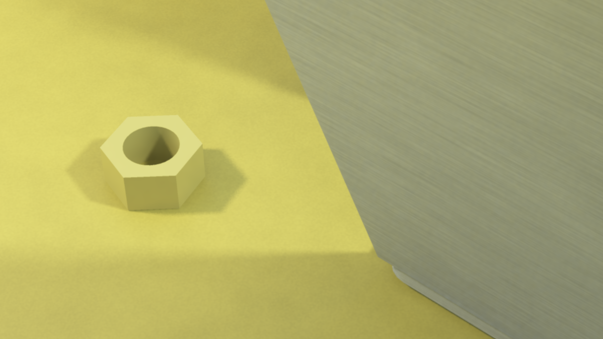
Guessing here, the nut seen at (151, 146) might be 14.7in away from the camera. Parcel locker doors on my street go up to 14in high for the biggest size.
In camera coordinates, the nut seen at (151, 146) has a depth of 16.1in.
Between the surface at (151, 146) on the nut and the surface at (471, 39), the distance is 7.7in.
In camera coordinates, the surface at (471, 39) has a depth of 8.9in.
